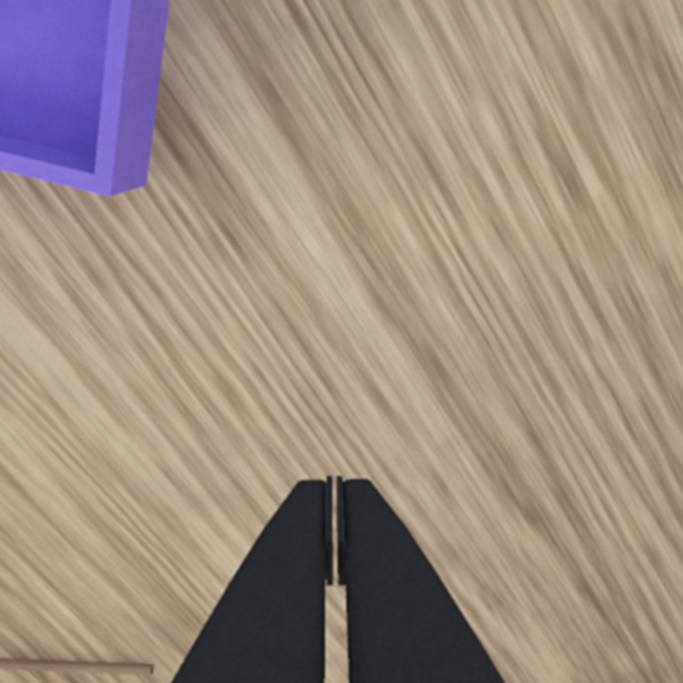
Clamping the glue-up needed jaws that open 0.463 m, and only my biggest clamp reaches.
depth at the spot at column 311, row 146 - 0.219 m
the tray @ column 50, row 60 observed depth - 0.207 m
